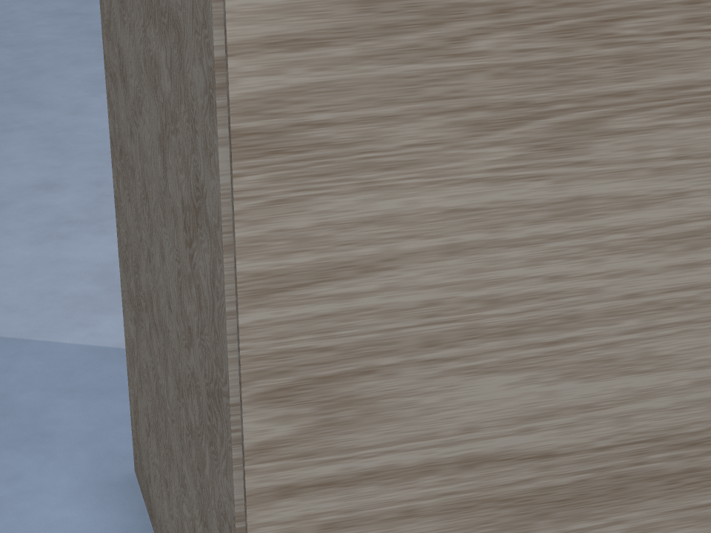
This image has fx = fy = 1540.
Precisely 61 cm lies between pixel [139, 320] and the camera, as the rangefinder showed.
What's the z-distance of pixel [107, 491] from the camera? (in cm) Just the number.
68
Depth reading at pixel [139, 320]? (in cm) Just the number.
61
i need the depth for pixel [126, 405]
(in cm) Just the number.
75.4
